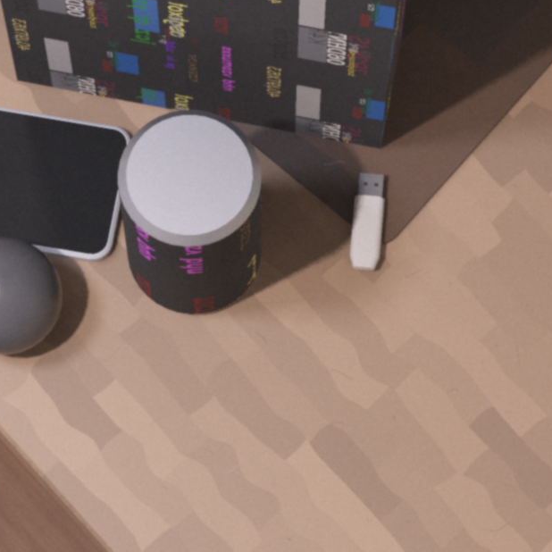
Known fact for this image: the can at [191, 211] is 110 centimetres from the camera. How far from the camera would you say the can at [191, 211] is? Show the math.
Distance from the camera = 110.0 cm (as stated)
So the depth is 110.0 cm.
